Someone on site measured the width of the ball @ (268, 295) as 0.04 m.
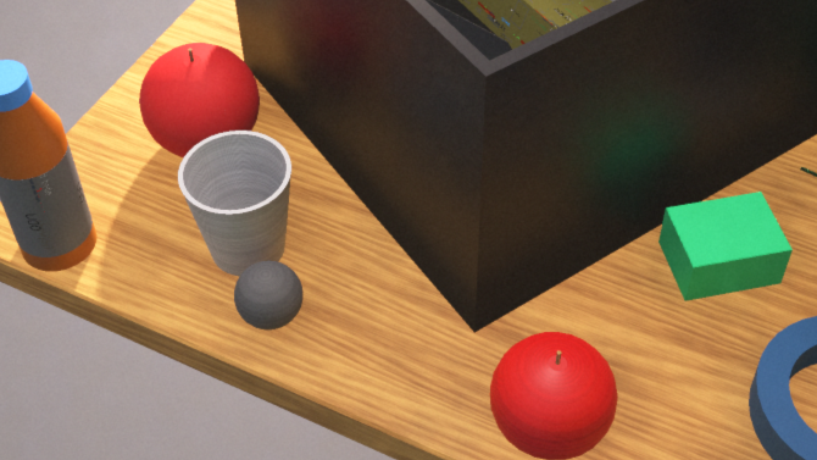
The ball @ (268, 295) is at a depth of 0.72 m.
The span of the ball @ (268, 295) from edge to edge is 0.04 m.
